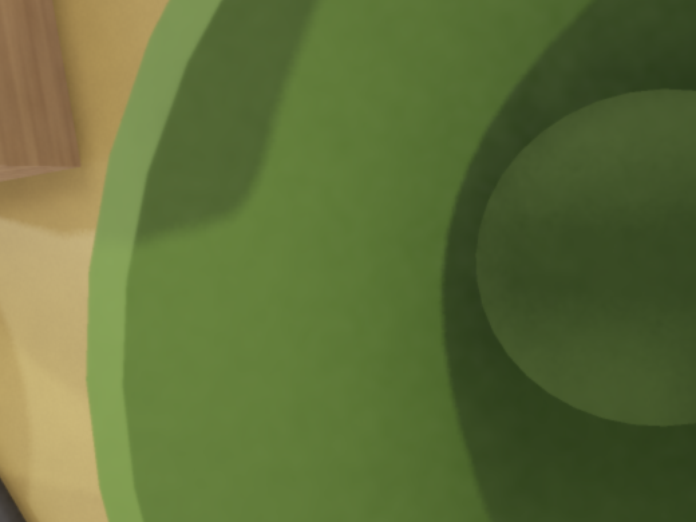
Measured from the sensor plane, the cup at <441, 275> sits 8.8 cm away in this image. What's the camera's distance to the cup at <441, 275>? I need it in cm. 8.8 cm
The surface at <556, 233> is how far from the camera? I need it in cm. 9.8 cm
